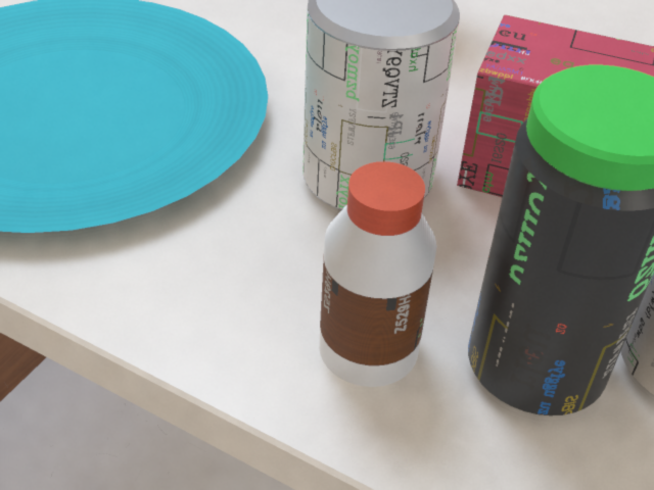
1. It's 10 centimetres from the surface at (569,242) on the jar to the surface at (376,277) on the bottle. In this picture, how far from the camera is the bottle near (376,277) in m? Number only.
0.463
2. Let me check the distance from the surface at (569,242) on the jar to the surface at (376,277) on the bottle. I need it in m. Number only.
0.1
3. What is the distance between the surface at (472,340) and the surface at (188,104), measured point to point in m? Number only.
0.318
